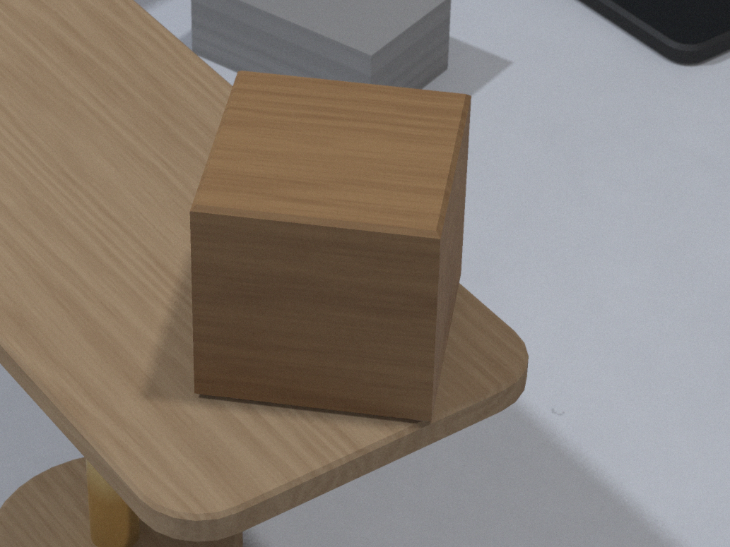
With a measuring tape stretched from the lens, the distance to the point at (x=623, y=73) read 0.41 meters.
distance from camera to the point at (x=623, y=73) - 0.41 meters.
